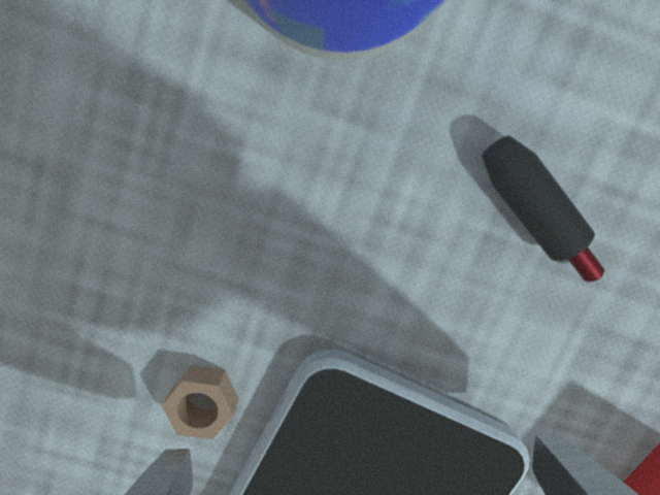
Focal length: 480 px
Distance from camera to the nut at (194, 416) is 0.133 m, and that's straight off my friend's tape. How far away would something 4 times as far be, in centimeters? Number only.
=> 53.2
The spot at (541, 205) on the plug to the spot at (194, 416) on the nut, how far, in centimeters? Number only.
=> 10.5
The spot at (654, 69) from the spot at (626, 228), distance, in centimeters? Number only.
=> 3.9
